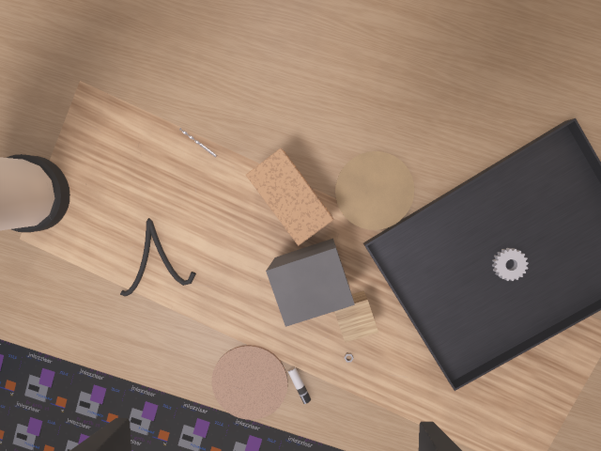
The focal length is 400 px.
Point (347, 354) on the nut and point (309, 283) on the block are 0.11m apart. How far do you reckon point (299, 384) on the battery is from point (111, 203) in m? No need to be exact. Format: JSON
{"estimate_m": 0.26}
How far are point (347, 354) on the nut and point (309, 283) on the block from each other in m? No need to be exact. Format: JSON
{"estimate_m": 0.11}
